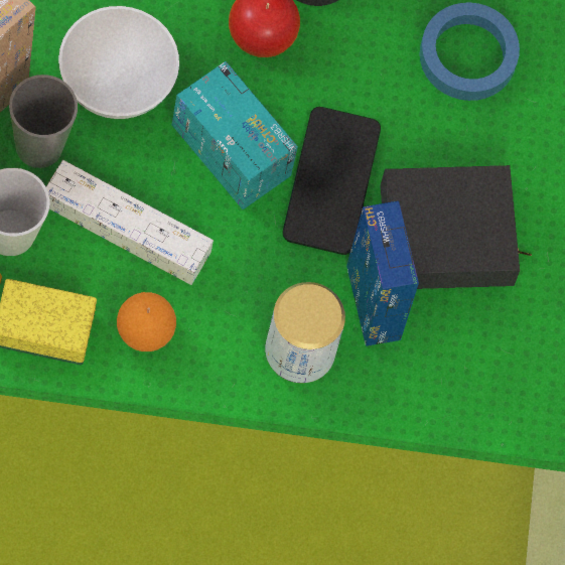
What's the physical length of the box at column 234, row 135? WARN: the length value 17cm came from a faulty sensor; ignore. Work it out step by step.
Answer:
Depth ≈ 503.2 cm
Edge pixels: (192, 84), (276, 185)
Size in the image = √((276 − 192)² + (185 − 84)²) = 131 px
Focal length ≈ 4750 px
Physical size = depth × size in the image / focal length = 503.2 × 131 / 4750 = 13.9 cm
